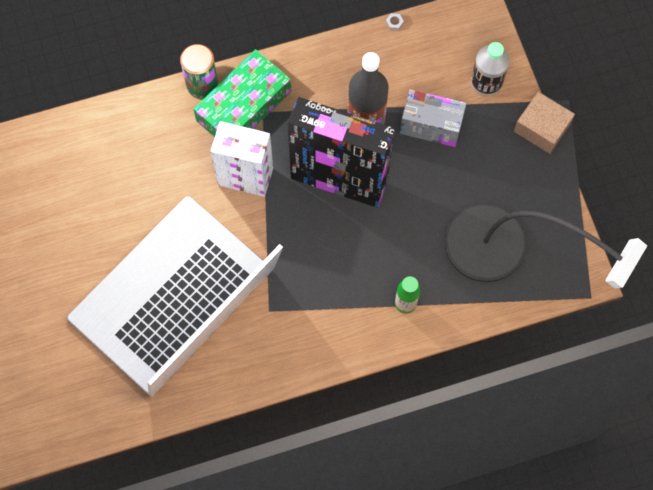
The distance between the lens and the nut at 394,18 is 2.71 m.
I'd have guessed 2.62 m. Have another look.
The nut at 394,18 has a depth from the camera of 2.71 m.
